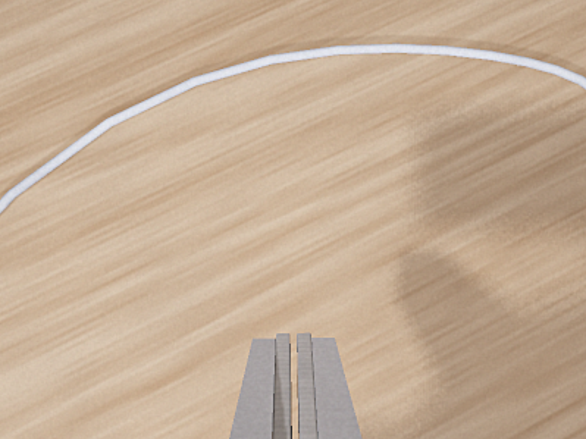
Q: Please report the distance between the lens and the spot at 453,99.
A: 257 millimeters
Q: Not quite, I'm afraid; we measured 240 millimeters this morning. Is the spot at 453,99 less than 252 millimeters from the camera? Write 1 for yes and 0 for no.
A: 1
